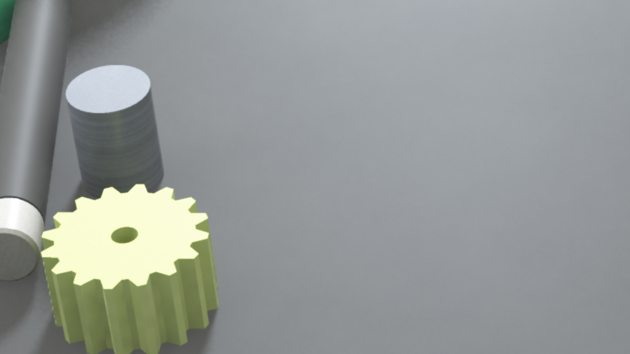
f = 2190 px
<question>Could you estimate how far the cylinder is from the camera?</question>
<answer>About 58.2 centimeters</answer>
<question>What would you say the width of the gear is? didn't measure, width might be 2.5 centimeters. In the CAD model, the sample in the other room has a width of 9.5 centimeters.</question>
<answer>About 4.2 centimeters</answer>
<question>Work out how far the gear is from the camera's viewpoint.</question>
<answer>About 53.4 centimeters</answer>
